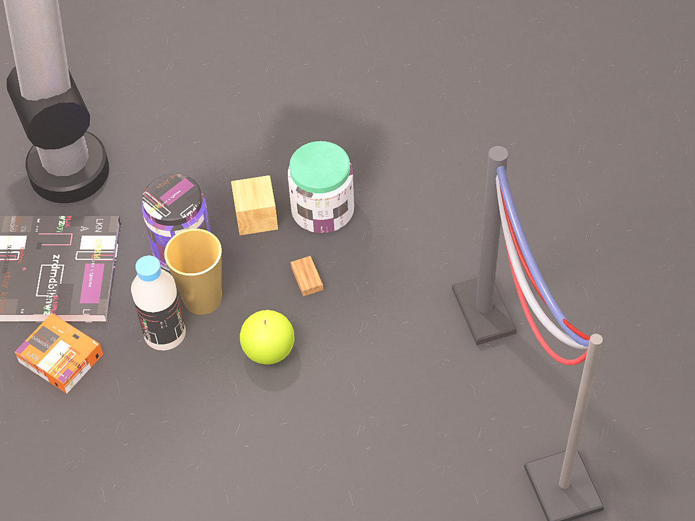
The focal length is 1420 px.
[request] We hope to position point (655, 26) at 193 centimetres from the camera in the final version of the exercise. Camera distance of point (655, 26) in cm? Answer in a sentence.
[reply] Seen from the camera, point (655, 26) lies at a depth of 215 centimetres.
